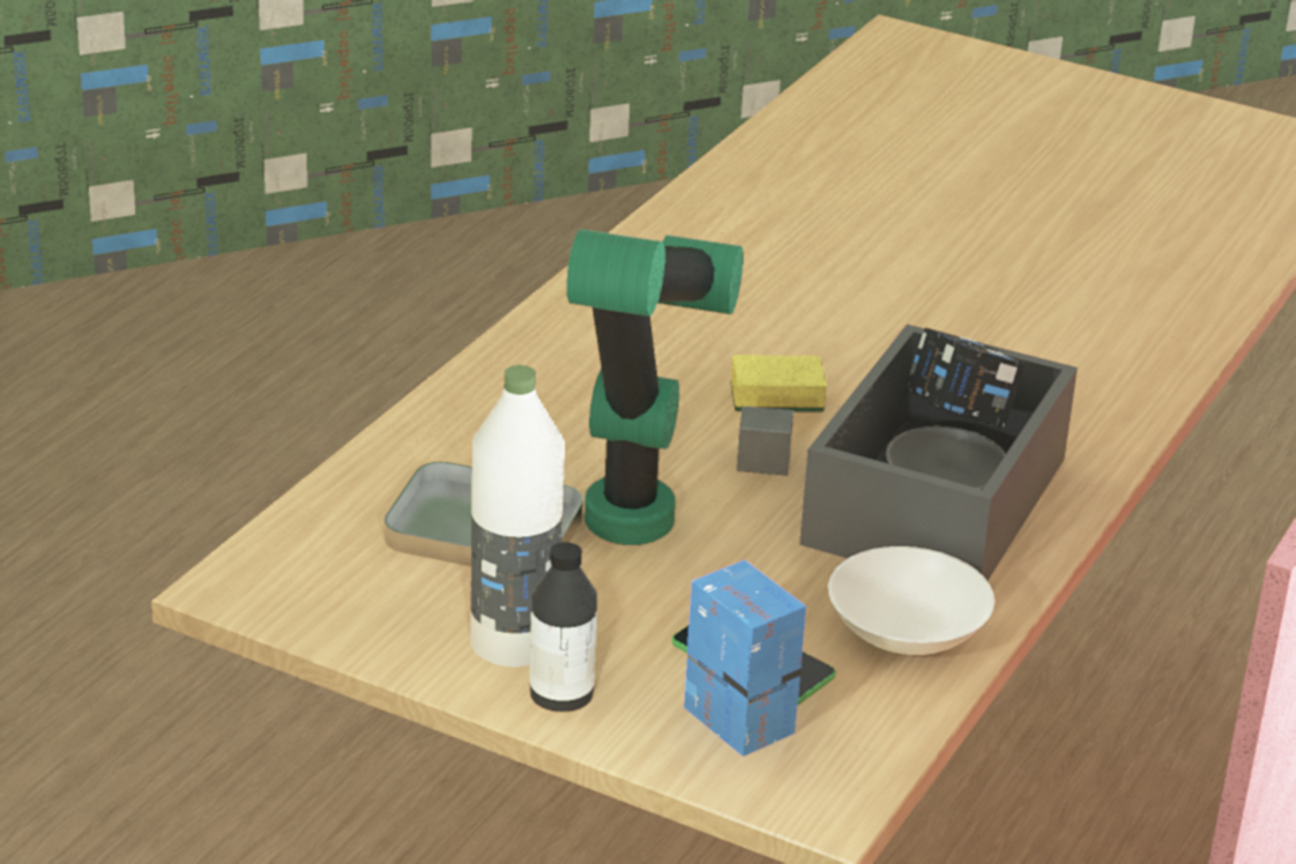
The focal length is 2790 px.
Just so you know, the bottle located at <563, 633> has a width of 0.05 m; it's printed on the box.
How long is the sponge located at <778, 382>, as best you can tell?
Around 0.09 m
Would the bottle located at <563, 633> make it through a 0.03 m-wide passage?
No
